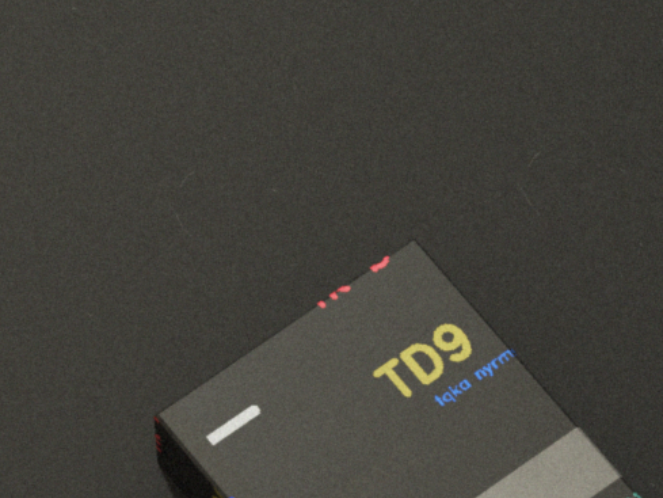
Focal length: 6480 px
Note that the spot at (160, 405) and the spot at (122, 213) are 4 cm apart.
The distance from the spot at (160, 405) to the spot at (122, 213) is 4 cm.
